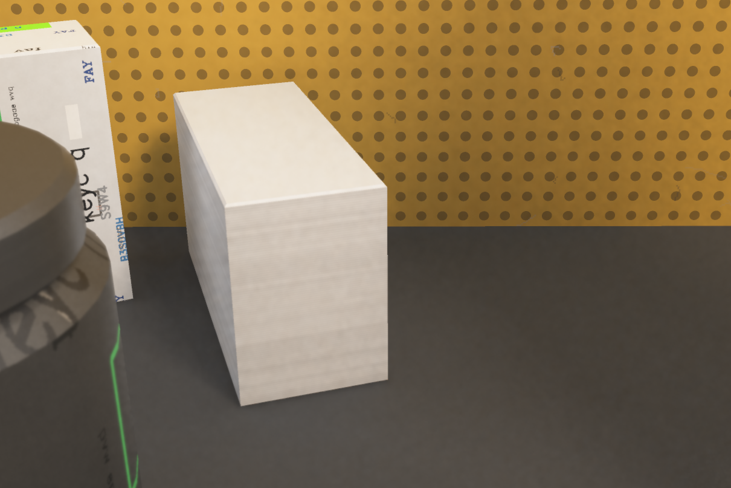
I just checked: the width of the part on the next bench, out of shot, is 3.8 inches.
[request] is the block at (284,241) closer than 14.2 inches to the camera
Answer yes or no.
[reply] Yes.
